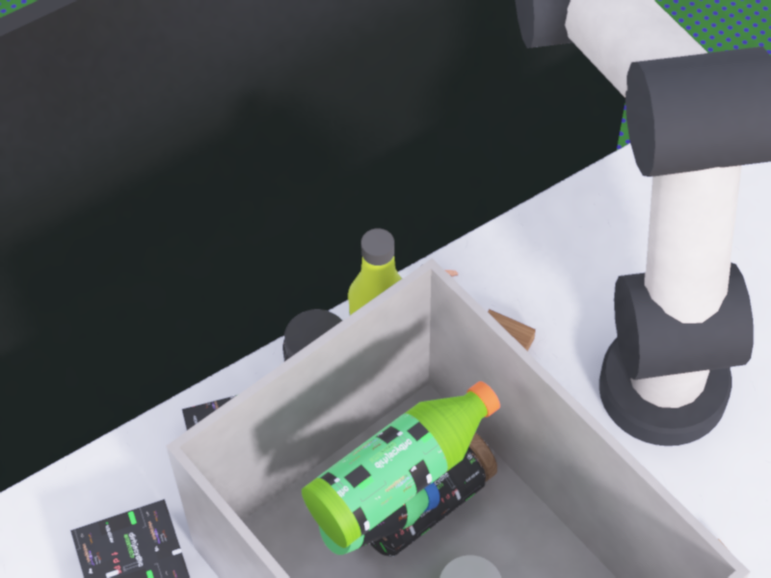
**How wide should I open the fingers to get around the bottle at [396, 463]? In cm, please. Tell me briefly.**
6 cm

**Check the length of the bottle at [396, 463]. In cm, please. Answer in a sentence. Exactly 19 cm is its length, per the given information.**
The answer is 19 cm.

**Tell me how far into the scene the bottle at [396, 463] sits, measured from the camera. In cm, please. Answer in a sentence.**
The depth is 135 cm.

